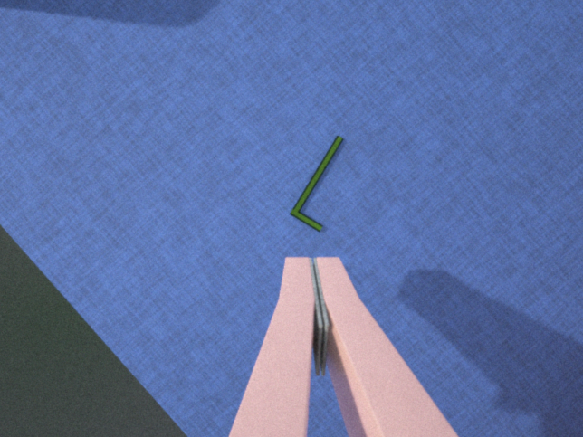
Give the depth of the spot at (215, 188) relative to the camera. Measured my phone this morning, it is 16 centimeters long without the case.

17.5 centimeters

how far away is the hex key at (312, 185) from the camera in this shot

17.3 centimeters

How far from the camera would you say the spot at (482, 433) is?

17.9 centimeters

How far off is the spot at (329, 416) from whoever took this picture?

17.6 centimeters

